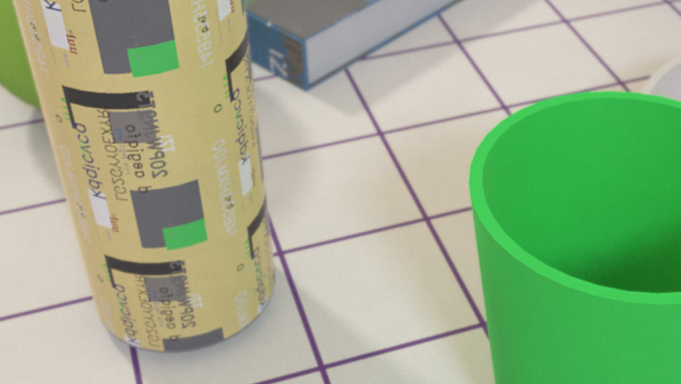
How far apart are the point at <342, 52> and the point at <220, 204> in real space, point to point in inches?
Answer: approx. 6 inches
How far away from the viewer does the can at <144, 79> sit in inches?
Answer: approx. 9.4 inches
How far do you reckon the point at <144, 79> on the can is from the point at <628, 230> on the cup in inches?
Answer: approx. 5.1 inches
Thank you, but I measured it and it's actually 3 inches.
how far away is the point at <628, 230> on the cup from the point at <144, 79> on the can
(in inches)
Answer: 3 inches
